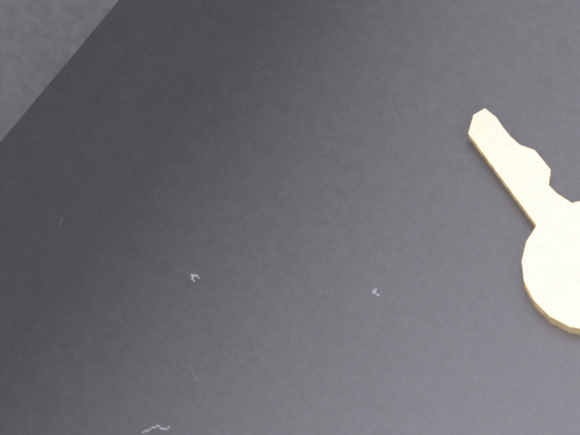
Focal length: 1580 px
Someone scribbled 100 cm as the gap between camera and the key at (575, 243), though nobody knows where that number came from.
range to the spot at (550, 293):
29.3 cm
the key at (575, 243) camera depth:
29.7 cm
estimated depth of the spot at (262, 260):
31 cm
